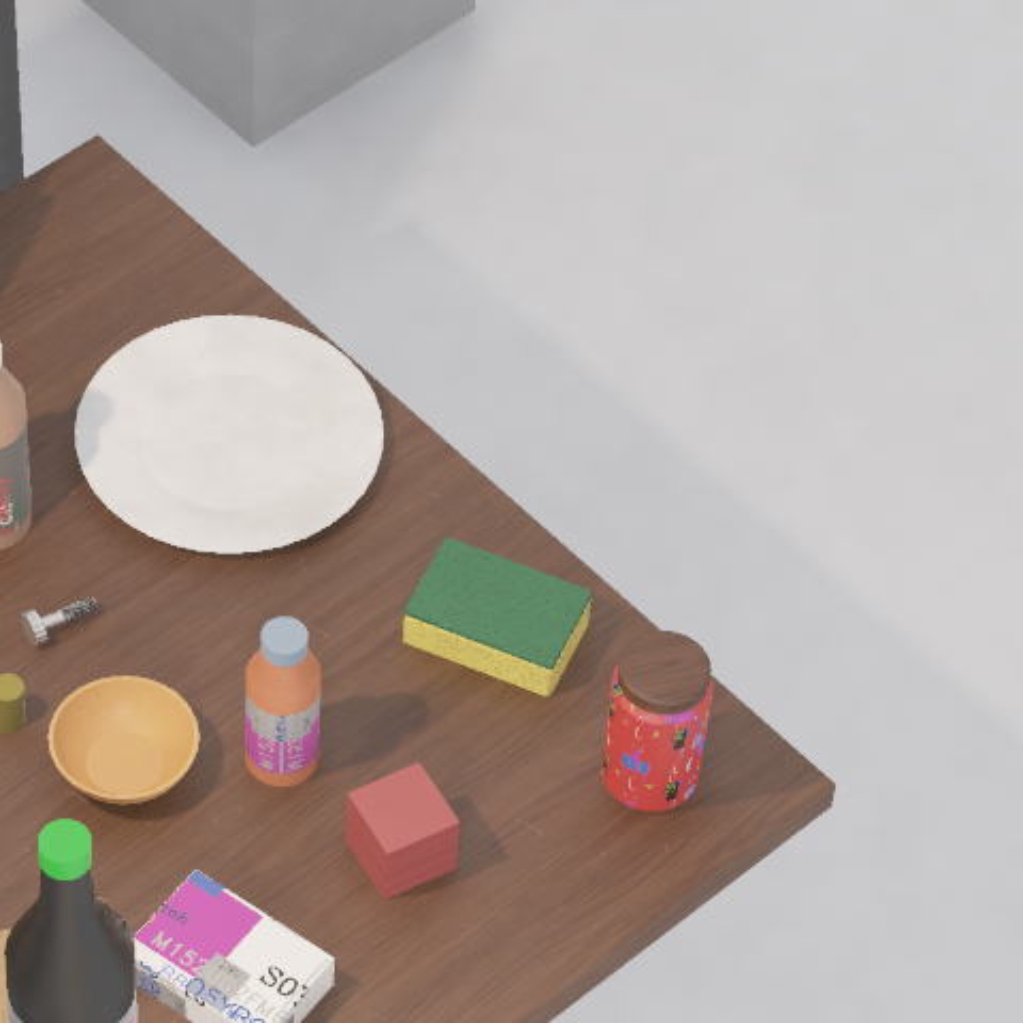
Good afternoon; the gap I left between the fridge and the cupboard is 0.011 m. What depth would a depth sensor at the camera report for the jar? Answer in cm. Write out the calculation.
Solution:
Physical size ≈ 6.4 cm
Opposite edges: (608, 713), (707, 727)
Size in pixels = √((707 - 608)² + (727 - 713)²) = 100 px
Focal length ≈ 4240 px
Depth = focal length × physical size / size in pixels = 4240 × 6.4 / 100 = 271.4 cm
